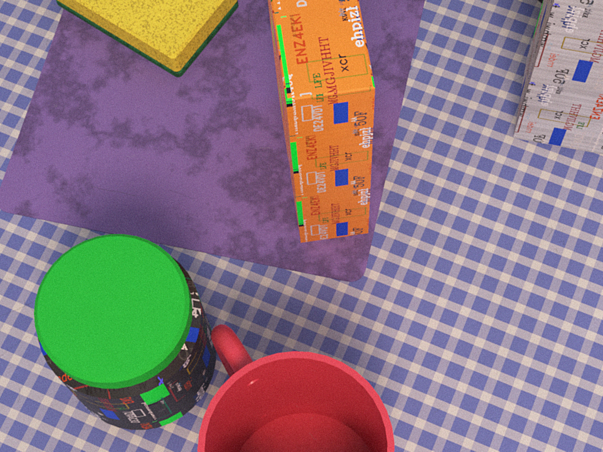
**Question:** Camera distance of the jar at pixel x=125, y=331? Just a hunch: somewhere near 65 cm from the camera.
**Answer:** 53 cm

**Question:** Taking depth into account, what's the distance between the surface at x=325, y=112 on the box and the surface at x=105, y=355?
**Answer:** 15 cm

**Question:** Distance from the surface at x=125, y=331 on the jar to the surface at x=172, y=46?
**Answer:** 21 cm

